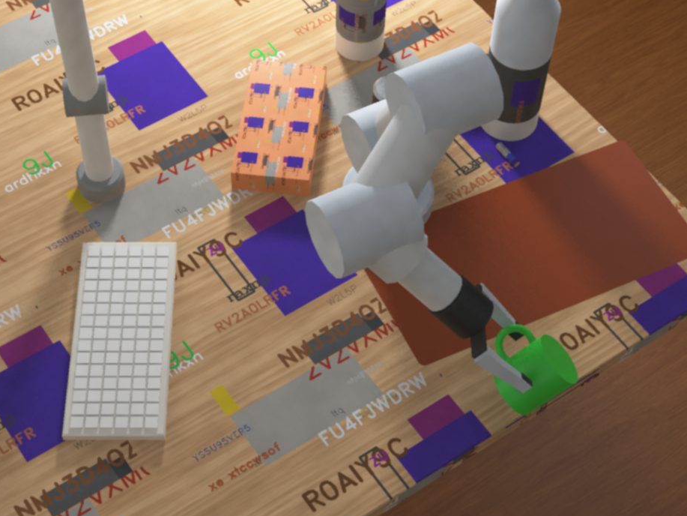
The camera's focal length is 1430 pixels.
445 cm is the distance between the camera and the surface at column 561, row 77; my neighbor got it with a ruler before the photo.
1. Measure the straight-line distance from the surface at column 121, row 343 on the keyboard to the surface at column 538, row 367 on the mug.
I get 74 cm.
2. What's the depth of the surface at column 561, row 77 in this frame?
The stated value is 445 cm.
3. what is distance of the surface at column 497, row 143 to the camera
The depth is 283 cm.
